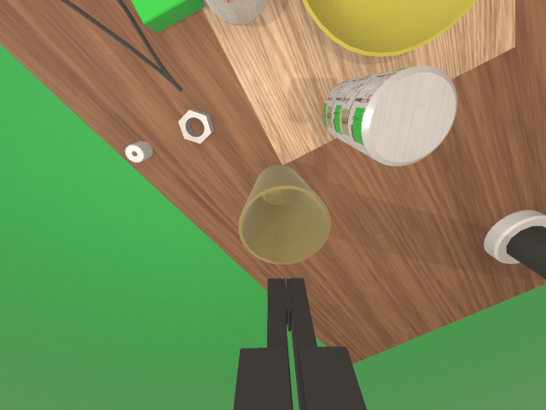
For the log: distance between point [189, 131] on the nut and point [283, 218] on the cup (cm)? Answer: 15.3 cm.
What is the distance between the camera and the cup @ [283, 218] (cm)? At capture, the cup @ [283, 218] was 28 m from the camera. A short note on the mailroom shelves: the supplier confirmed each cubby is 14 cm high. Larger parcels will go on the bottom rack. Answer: About 28.1 cm, going by the photo. Is 28 m a typo?
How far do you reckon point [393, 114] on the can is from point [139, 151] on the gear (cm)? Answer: 25.6 cm.
